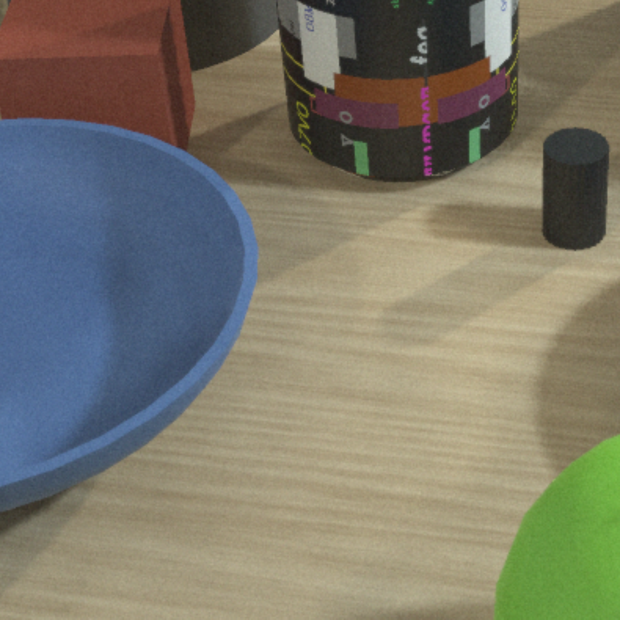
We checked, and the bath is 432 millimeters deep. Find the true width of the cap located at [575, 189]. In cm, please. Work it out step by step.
Depth ≈ 39.2 cm
Edge pixels: (544, 188), (606, 189)
Size in pixels = sqrt((606 - 544)^2 + (189 - 188)^2) = 62 px
Focal length ≈ 1570 px
Real size = depth * size in pixels / focal length = 39.2 * 62 / 1570 = 1.5 cm
